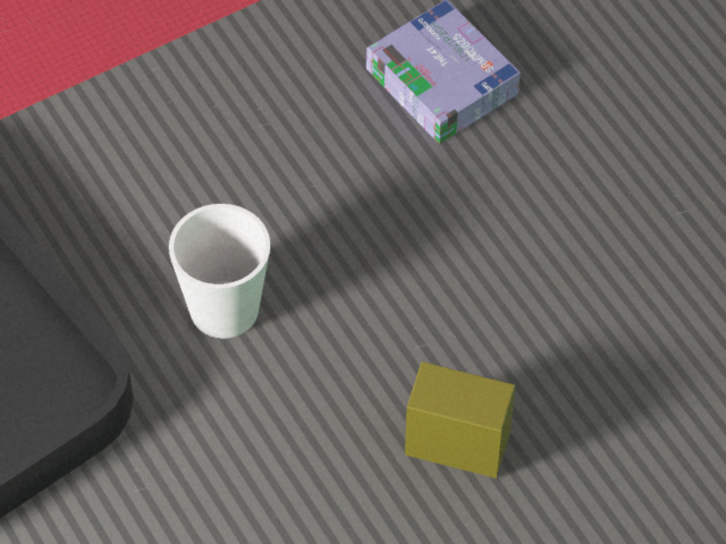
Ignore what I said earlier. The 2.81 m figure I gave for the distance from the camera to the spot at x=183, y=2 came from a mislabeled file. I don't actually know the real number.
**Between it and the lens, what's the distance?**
I'd estimate 3.12 m.

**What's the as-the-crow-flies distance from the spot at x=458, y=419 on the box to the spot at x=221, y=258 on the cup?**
My estimate is 0.23 m.

